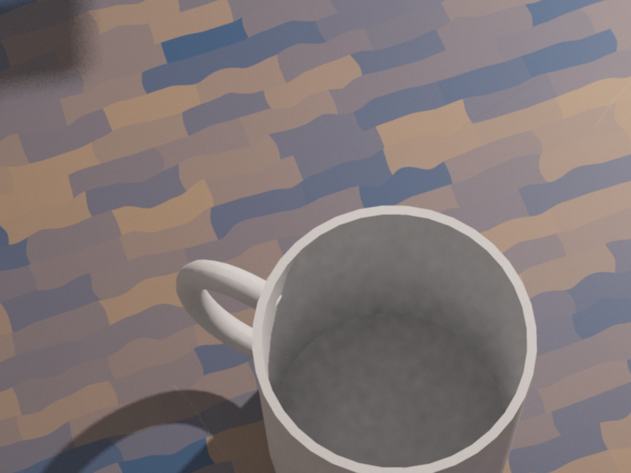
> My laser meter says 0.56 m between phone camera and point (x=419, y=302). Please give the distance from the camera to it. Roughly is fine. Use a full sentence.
Measured from the camera, point (x=419, y=302) is 0.56 m away.
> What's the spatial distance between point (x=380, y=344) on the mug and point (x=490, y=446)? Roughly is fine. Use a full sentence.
Measured in 3D, the distance from point (x=380, y=344) on the mug to point (x=490, y=446) is 0.09 m.
